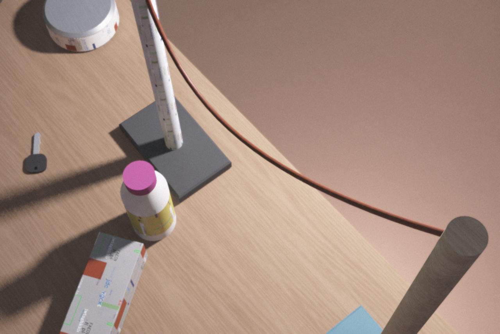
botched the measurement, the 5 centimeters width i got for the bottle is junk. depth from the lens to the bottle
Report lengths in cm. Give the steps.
Actual size ≈ 4.4 cm
Edges: (124, 207), (169, 194)
Size in the image = √((169 - 124)² + (207 - 194)²) = 47 px
Focal length ≈ 740 px
Depth = focal length · actual size / size in the image = 740 · 4.4 / 47 = 69.3 cm
